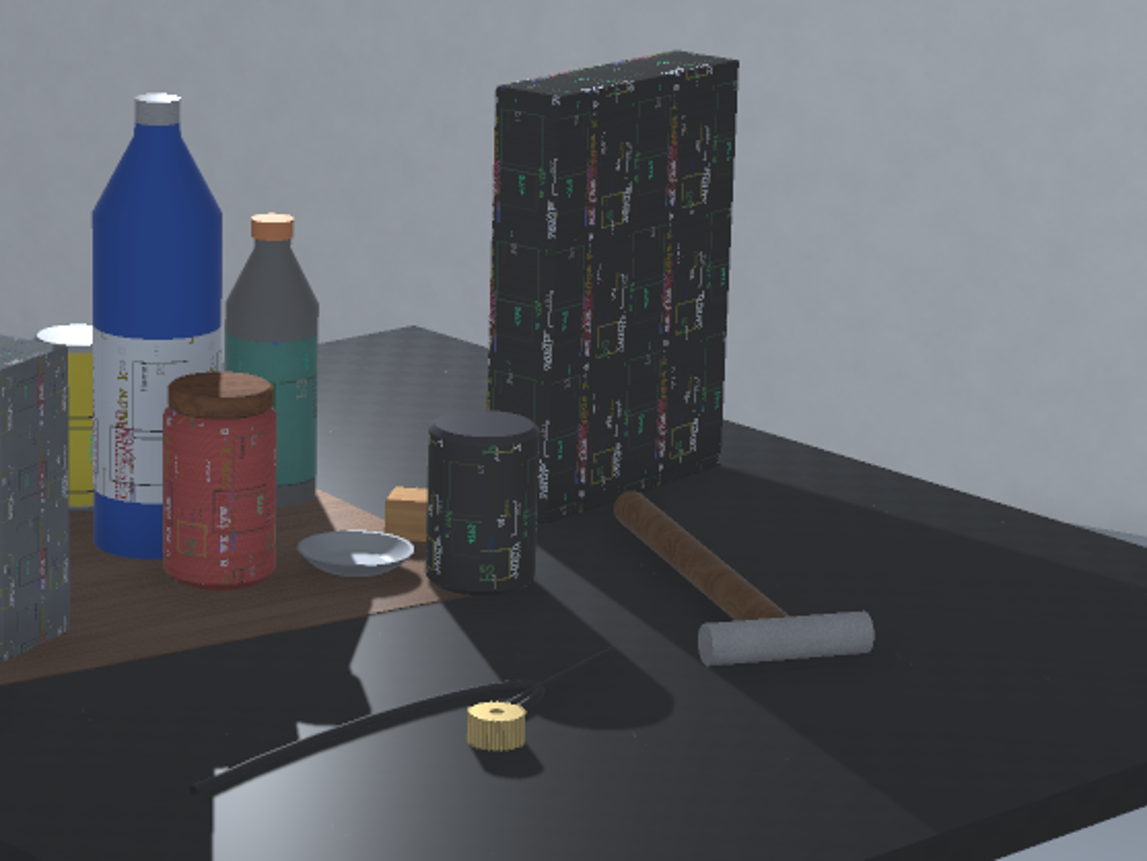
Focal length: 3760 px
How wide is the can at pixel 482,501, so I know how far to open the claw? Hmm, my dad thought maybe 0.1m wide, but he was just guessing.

0.07m.

